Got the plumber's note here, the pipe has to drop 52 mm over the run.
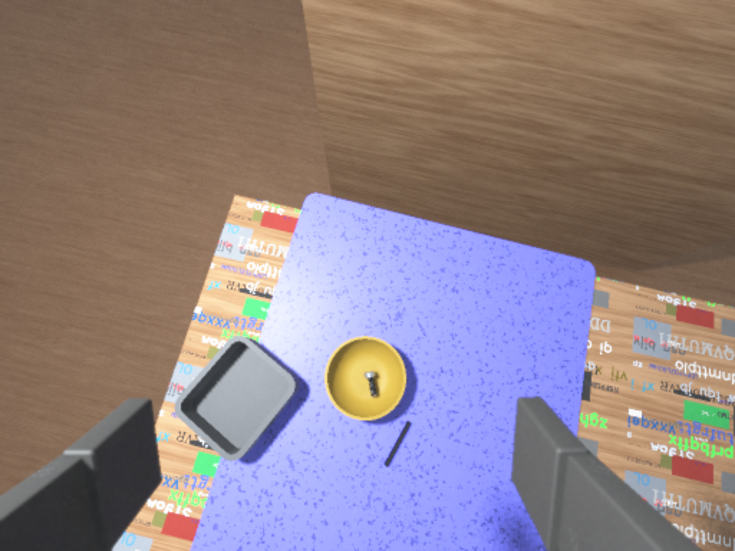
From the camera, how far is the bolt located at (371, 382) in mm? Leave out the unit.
396
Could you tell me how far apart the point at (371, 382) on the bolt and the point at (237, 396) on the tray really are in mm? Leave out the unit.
143
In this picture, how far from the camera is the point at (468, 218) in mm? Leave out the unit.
1138
